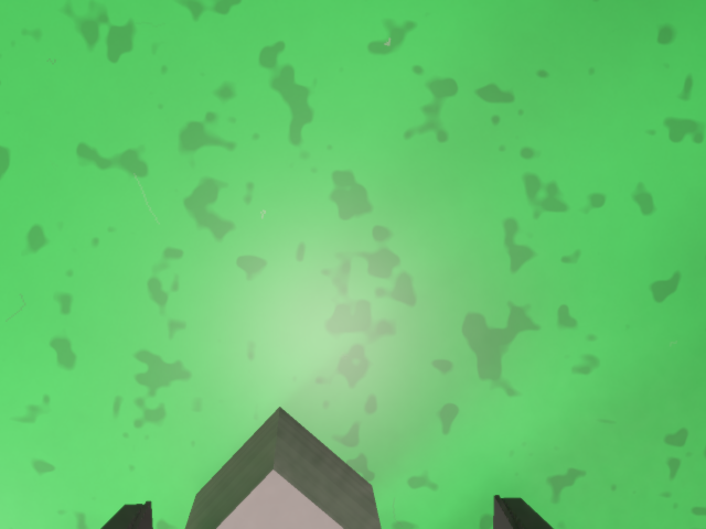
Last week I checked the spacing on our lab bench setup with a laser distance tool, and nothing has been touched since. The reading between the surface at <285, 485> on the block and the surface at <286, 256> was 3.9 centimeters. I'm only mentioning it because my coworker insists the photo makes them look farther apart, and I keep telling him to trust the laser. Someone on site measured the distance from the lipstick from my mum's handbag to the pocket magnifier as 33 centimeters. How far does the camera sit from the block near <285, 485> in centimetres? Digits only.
8.7

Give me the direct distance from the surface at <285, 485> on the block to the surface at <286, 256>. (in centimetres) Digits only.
3.9

